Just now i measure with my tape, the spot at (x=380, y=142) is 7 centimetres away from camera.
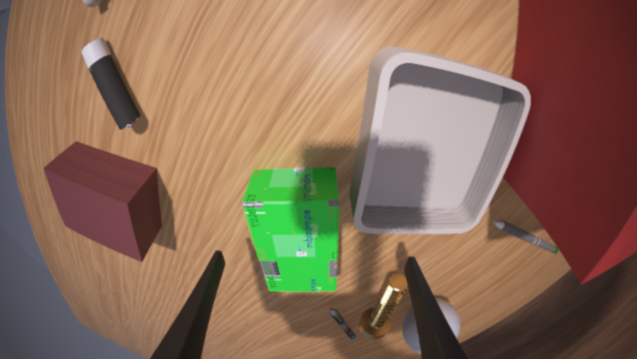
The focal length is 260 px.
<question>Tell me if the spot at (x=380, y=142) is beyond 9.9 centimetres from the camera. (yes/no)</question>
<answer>No</answer>
